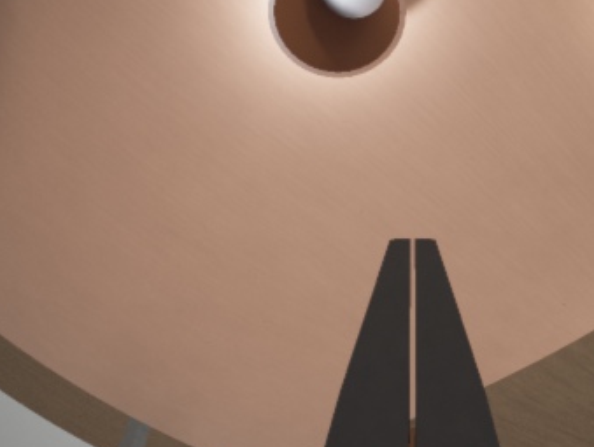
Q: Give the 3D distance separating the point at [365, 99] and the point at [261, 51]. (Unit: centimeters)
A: 8
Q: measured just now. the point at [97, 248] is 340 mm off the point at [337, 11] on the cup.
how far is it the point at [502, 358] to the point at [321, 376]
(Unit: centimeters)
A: 20.7
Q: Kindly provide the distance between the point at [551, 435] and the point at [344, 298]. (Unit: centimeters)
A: 226.2
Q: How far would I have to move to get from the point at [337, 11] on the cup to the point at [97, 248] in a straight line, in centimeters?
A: 34
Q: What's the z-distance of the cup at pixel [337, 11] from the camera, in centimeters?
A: 25
